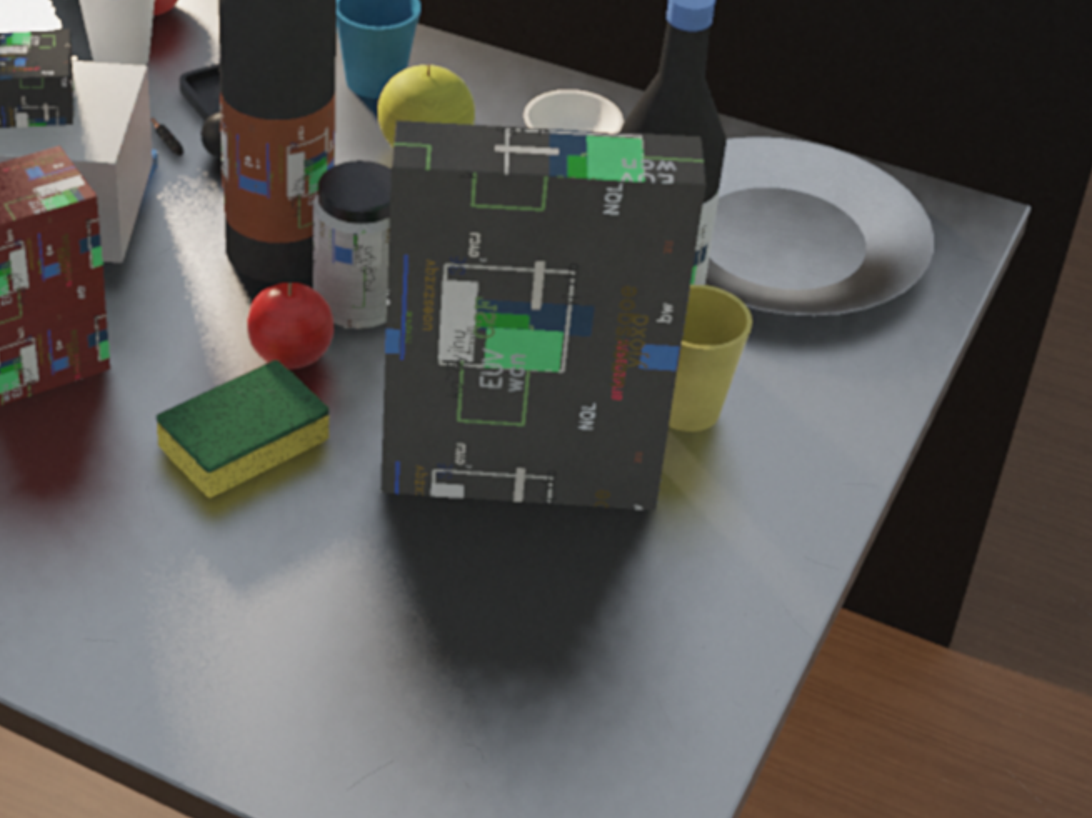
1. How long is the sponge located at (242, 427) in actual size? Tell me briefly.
Somewhere around 0.11m.
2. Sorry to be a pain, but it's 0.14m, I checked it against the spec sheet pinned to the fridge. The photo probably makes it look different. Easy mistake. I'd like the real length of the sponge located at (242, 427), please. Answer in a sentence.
I'll go with the given 0.14m.
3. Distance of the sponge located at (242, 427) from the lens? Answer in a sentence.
The camera is 1.82m from the sponge located at (242, 427).
